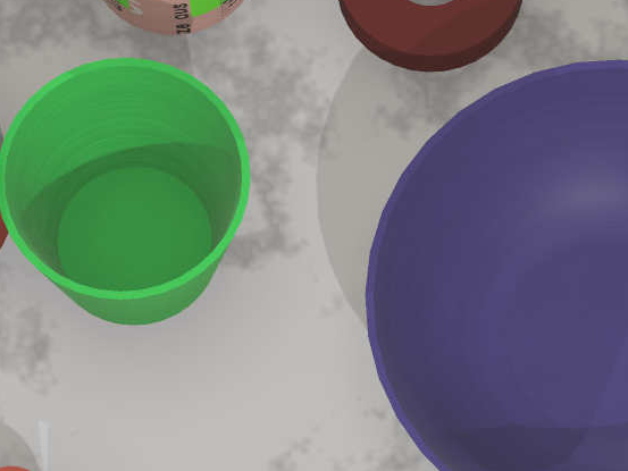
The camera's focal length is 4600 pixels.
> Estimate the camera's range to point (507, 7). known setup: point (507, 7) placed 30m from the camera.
30m can't be right. It looks like about 1.73m.
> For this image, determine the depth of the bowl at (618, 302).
About 1.71m
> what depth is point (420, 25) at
About 1.73m
